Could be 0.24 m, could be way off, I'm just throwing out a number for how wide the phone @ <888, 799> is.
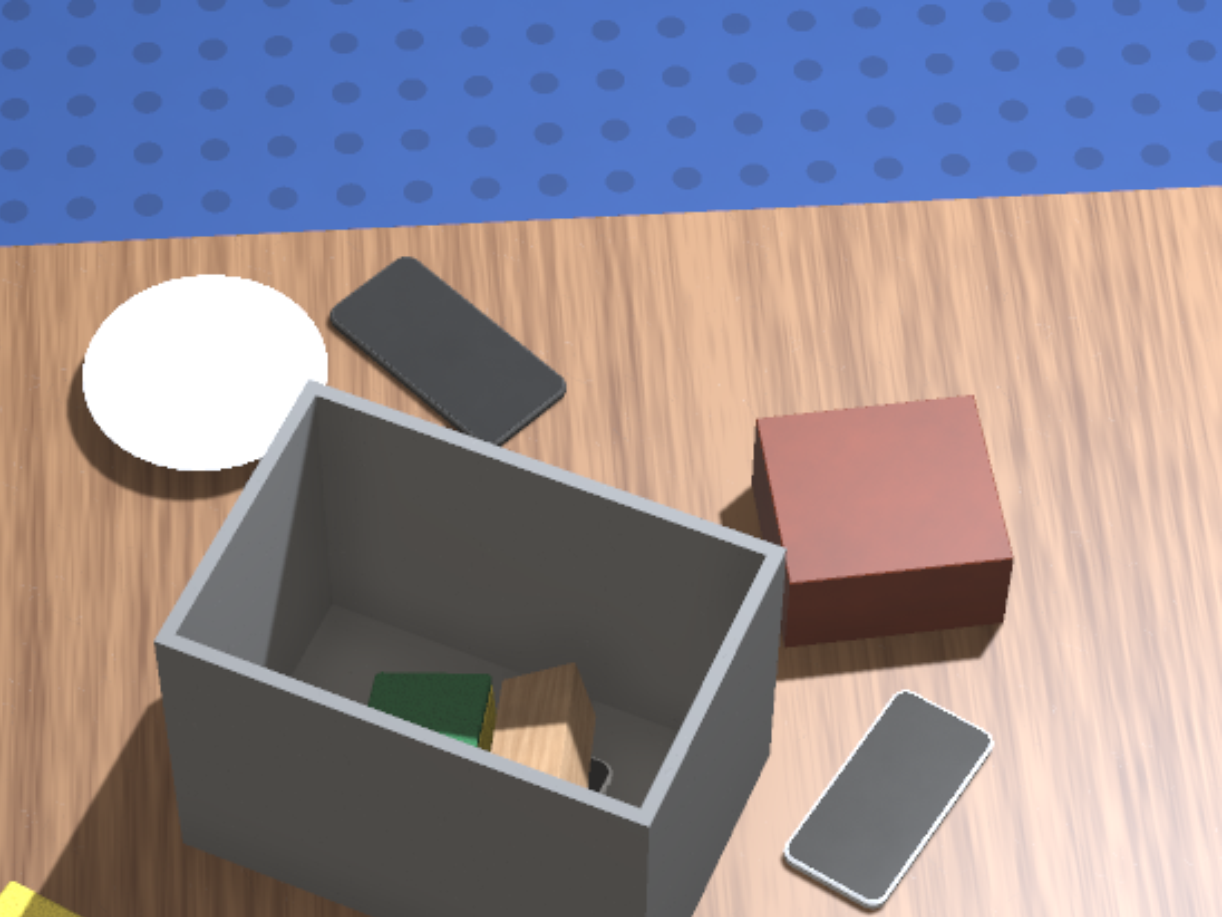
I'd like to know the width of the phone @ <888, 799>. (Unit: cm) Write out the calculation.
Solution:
Depth ~ 247.3 cm
Edge pixels: (843, 766), (934, 830)
Size in the image = sqrt((934 - 843)**2 + (830 - 766)**2) = 111 px
Focal length ~ 4100 px
Real size = depth * size in the image / focal length = 247.3 * 111 / 4100 = 6.7 cm
